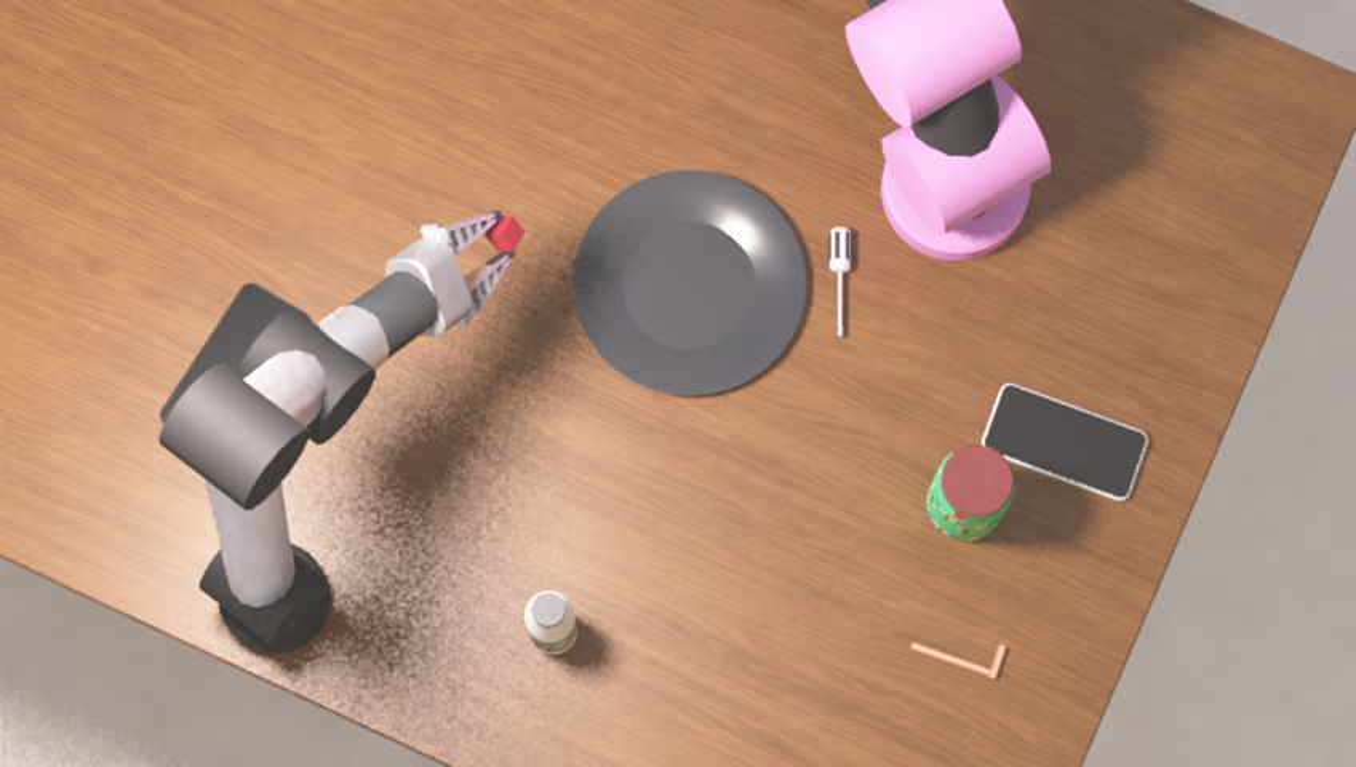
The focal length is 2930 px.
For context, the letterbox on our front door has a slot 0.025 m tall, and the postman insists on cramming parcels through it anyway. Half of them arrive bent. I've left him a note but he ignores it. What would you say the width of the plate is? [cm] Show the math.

Distance ≈ 279.4 cm
Edges: (608, 202), (770, 363)
Size in the image = √((770 - 608)² + (363 - 202)²) = 228 px
Physical size = distance · size in the image / focal length = 279.4 · 228 / 2930 = 21.7 cm
